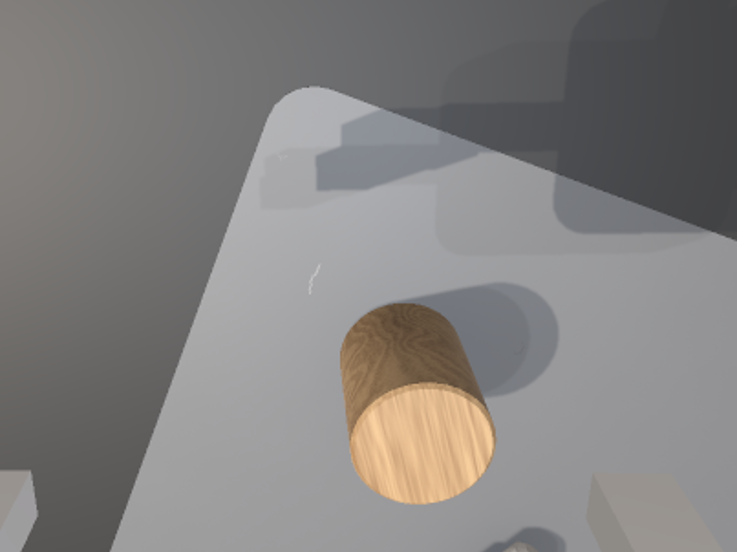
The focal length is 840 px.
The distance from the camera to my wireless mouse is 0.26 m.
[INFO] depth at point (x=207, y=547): 0.304 m.
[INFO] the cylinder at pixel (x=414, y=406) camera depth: 0.226 m.
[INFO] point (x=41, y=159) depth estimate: 0.241 m.
